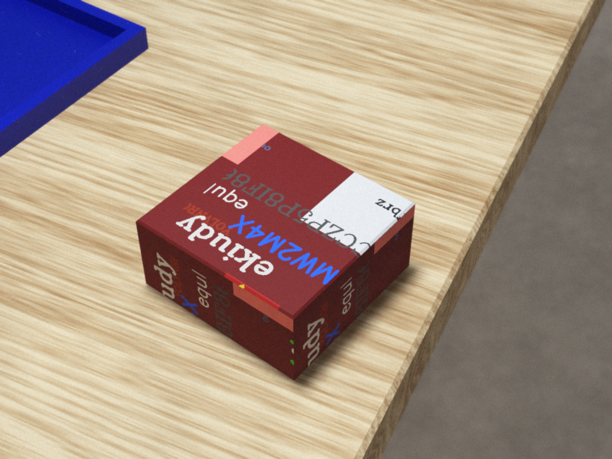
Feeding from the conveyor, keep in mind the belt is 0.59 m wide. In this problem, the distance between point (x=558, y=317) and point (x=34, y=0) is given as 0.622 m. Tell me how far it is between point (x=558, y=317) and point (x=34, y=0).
0.622 m
